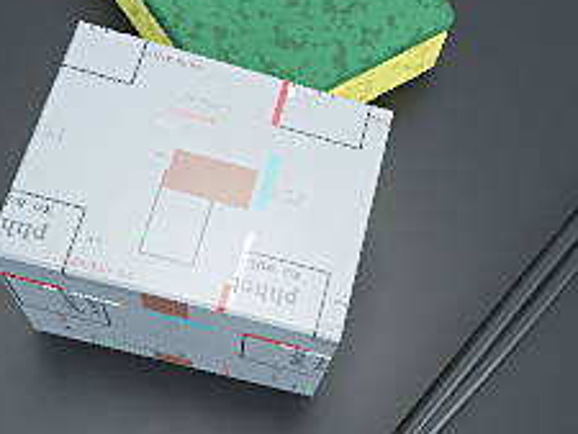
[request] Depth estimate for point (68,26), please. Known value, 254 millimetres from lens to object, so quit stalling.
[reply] 254 millimetres
